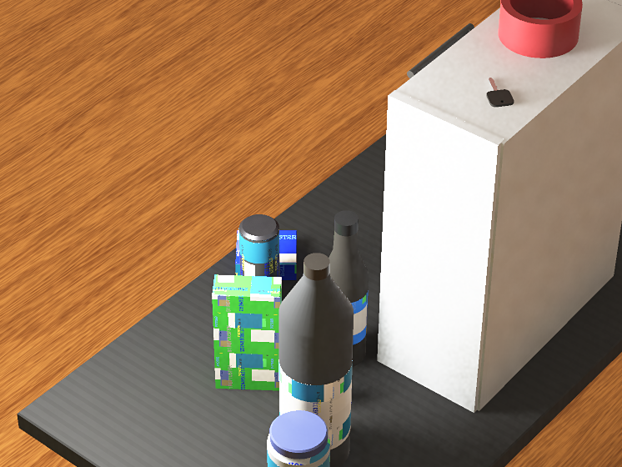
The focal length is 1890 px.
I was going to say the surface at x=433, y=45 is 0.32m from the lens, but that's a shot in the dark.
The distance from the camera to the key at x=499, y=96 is 2.21m.
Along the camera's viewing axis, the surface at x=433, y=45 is 4.63m out.
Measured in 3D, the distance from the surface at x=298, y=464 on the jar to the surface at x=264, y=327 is 0.23m.
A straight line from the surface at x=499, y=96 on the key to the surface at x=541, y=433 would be 1.55m long.
